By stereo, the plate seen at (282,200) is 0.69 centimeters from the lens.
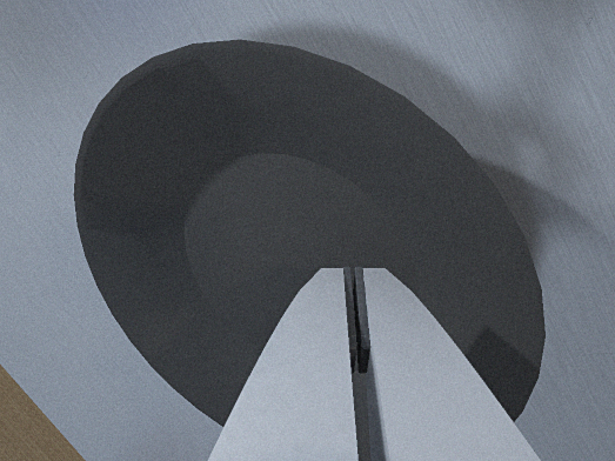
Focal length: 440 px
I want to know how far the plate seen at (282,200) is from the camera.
It looks closer to 16.4 centimeters, so I'd double-check that 0.69 centimeters.
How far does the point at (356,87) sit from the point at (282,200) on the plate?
6.2 centimeters
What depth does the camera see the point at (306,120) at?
13.6 centimeters
